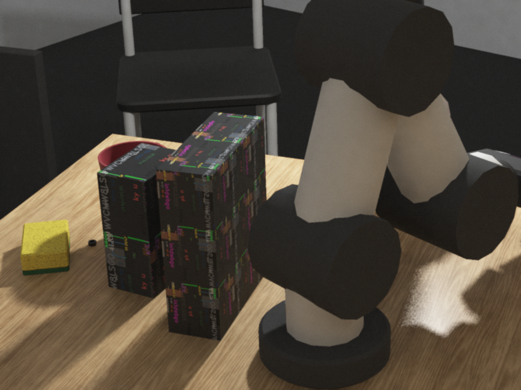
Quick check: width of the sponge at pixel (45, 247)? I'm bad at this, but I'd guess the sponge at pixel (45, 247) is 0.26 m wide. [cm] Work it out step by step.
Depth ~ 134.4 cm
Endpoints: (20, 249), (69, 245)
Size in pixels = sqrt((69 - 20)**2 + (249 - 245)**2) = 49 px
Focal length ~ 1110 px
Real size = depth * size in pixels / focal length = 134.4 * 49 / 1110 = 5.9 cm
